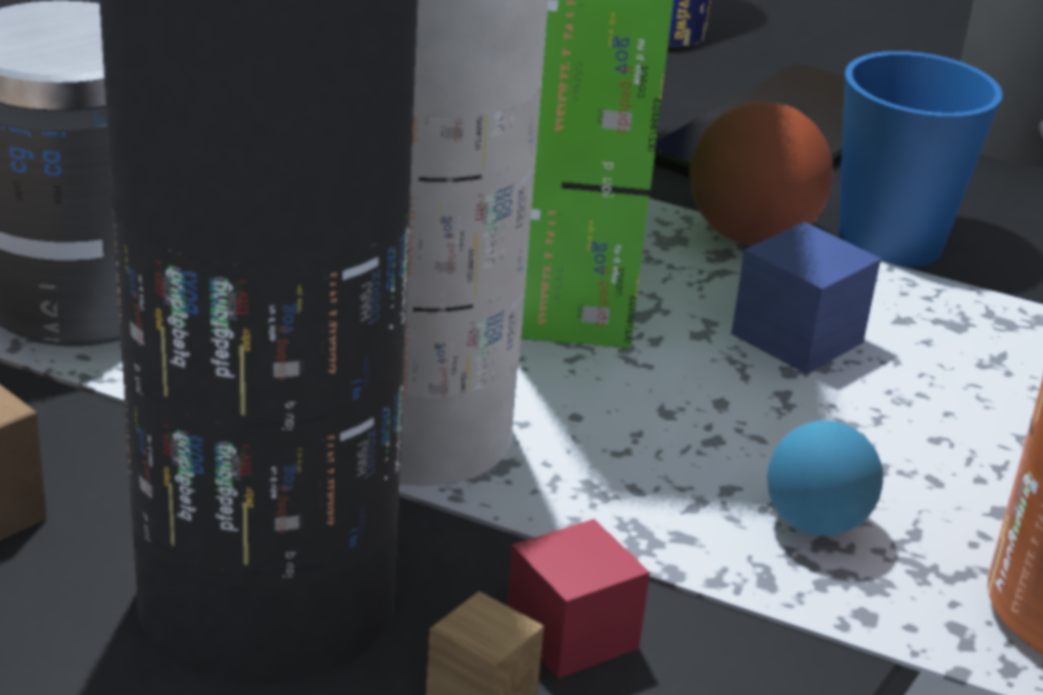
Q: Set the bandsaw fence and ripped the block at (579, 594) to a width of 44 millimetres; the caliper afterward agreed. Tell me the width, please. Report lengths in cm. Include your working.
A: True size = 4.4 cm (from the question)
No estimate is needed, so the answer is 4.4 cm.
